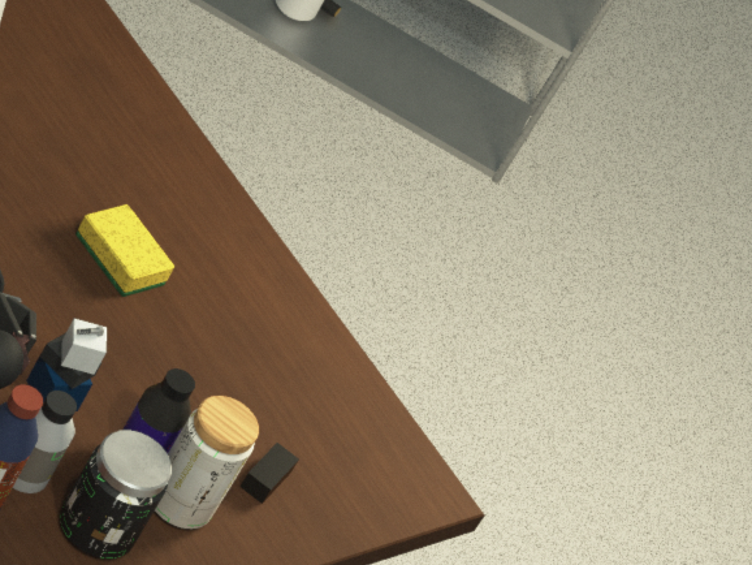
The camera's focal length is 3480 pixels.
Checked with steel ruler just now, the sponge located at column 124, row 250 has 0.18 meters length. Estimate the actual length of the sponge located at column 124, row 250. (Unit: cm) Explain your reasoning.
Actual size = 18.0 cm (your figure)
Answer: 18.0 cm
